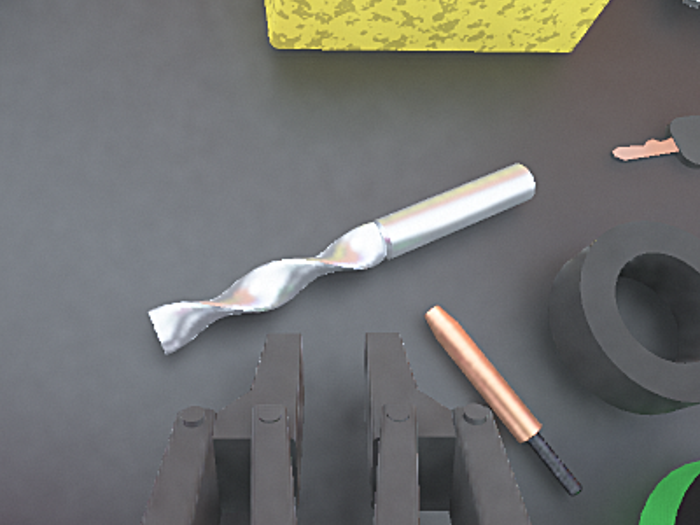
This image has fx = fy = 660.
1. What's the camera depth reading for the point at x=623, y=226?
19.4 centimetres
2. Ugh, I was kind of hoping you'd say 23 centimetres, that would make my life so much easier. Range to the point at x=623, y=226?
19.4 centimetres
